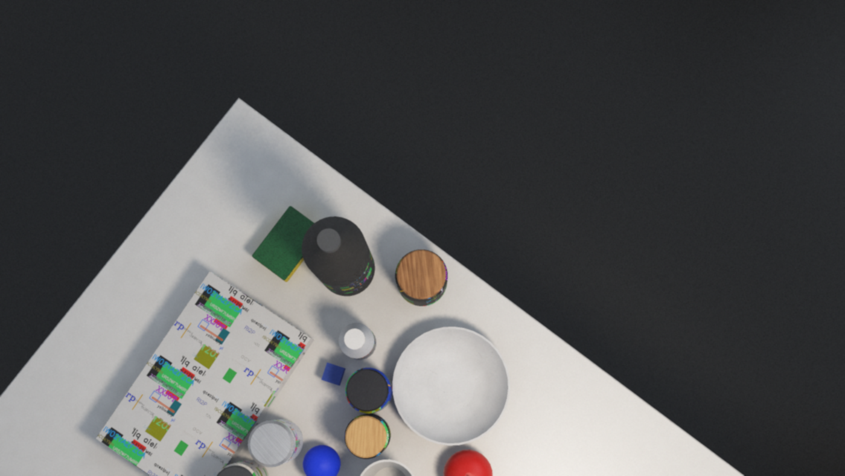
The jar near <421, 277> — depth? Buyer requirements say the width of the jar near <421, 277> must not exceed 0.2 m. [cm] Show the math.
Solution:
Actual size ≈ 7.6 cm
Edges: (395, 277), (447, 277)
Size in the image = 447 - 395 = 52 px
Focal length ≈ 1120 px
Distance from the camera = focal length × actual size / size in the image = 1120 × 7.6 / 52 = 163.7 cm
